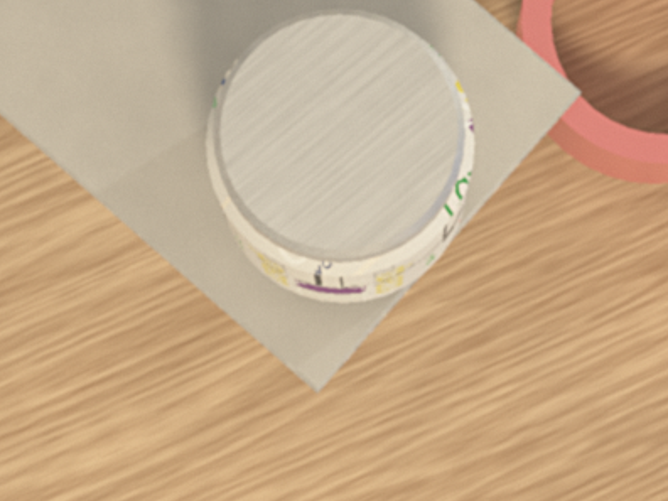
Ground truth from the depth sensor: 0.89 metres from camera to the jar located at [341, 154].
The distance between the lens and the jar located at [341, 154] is 0.89 metres.
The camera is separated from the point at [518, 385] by 1.16 metres.
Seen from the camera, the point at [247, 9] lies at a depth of 1.01 metres.
